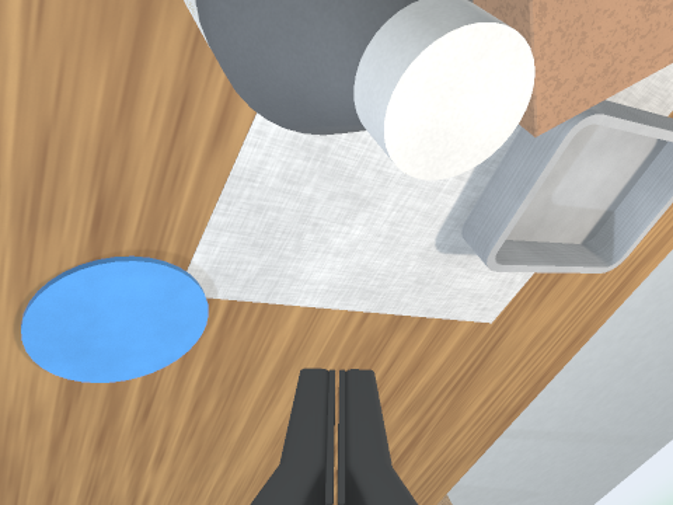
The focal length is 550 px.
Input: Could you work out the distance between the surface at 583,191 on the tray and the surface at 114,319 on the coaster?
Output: Close to 336 millimeters.
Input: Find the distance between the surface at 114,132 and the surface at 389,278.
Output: About 214 millimeters apart.
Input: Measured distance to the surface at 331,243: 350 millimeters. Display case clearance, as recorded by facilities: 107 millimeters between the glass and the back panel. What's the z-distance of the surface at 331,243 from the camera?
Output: The camera is 350 millimeters from the surface at 331,243.
